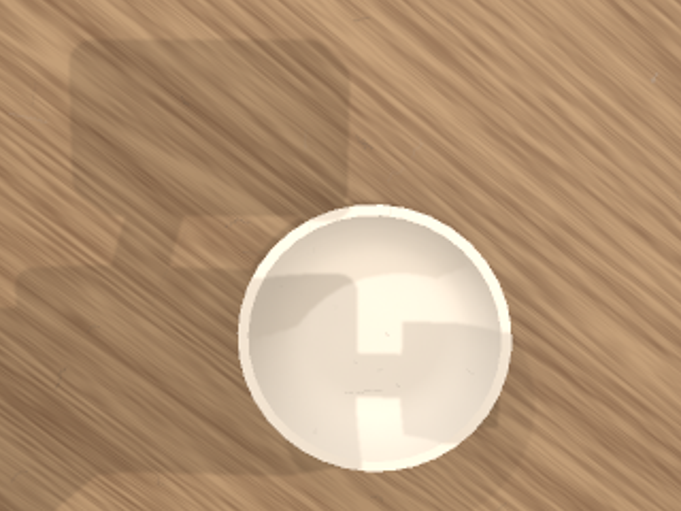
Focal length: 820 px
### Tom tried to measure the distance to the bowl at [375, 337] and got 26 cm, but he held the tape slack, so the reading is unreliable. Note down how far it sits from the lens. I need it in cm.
24.9

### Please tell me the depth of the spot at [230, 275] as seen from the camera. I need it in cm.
25.5

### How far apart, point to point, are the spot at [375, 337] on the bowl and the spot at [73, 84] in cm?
11.6

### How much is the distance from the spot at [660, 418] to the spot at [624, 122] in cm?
9.3

